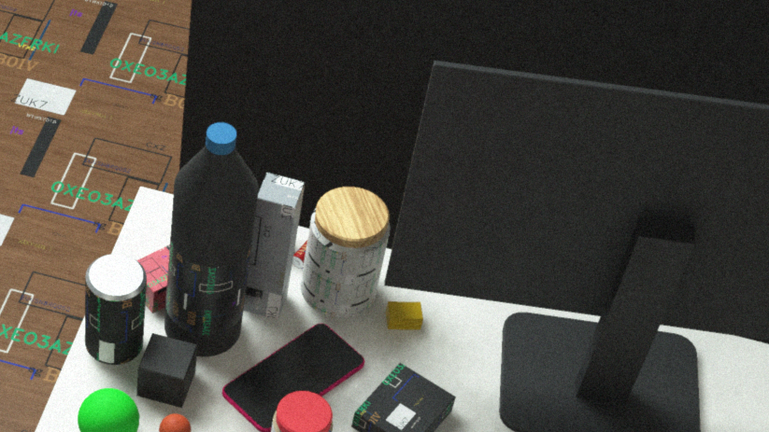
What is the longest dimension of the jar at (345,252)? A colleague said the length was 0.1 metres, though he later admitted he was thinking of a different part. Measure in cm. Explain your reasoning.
Depth ≈ 195.7 cm
Endpoints: (335, 316), (356, 187)
Apparent size = √((356 - 335)² + (316 - 187)²) = 131 px
Focal length ≈ 1740 px
True size = depth · apparent size / focal length = 195.7 · 131 / 1740 = 14.7 cm
